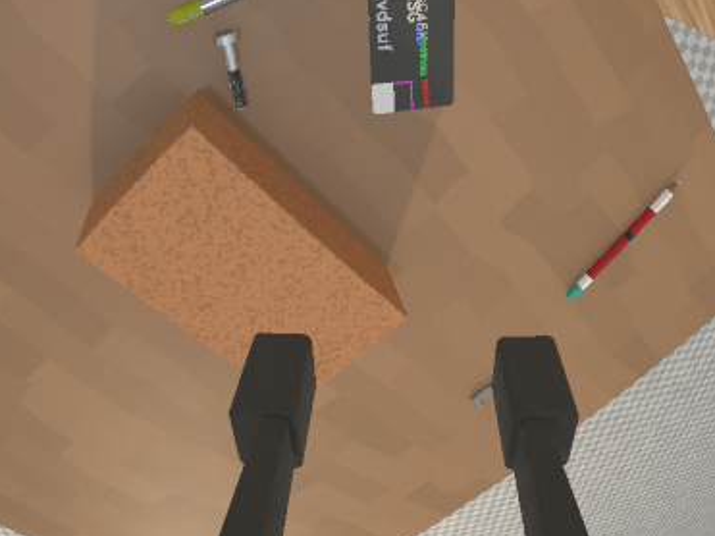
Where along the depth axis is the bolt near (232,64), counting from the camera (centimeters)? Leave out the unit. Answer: 34.3
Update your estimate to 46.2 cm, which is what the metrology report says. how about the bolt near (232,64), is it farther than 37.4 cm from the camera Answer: yep
